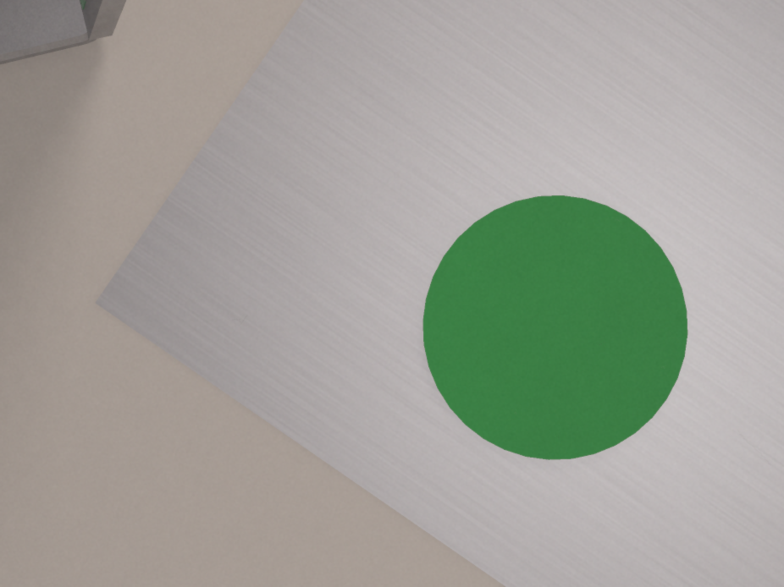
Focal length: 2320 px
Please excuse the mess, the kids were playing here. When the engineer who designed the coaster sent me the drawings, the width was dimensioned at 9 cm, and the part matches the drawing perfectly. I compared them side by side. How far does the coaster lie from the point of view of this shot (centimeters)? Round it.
79
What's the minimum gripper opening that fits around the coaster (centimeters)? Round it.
9
